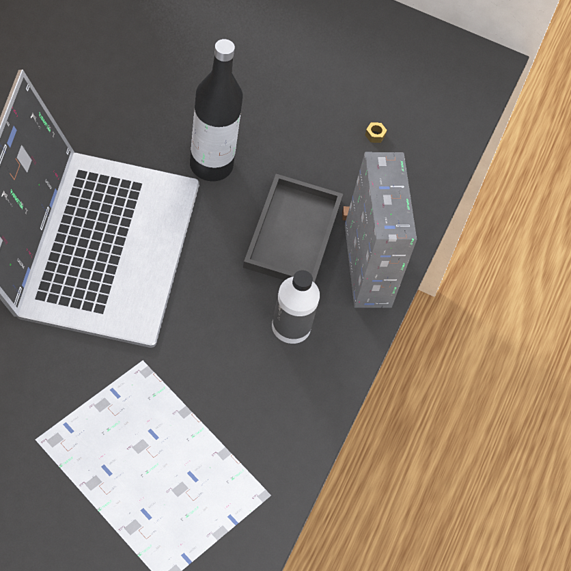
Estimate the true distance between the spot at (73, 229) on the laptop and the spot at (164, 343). about 0.25 m
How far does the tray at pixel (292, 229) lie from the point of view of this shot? about 2.19 m
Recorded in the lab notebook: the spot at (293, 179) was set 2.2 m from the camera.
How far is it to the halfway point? 1.1 m
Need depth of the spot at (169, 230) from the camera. about 2.13 m
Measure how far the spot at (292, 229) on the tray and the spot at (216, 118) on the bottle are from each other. about 0.24 m
